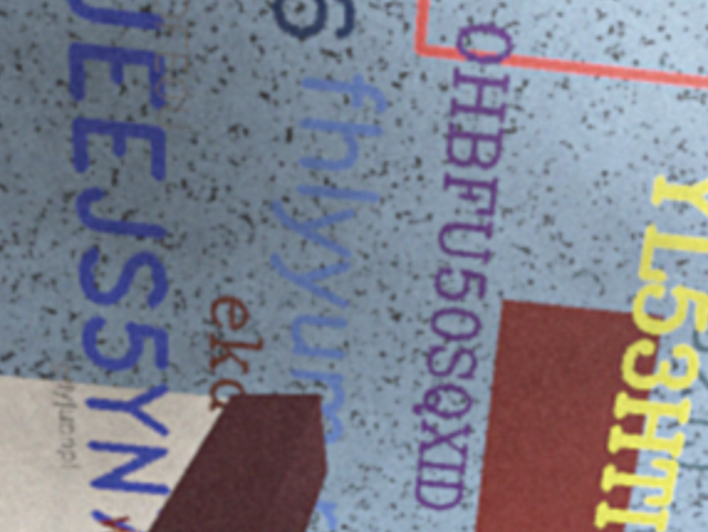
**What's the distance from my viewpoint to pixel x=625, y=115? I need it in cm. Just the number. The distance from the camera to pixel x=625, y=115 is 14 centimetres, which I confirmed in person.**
14

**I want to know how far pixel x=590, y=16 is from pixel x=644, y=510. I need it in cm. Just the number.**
9.6

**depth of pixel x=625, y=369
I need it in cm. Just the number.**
15.6

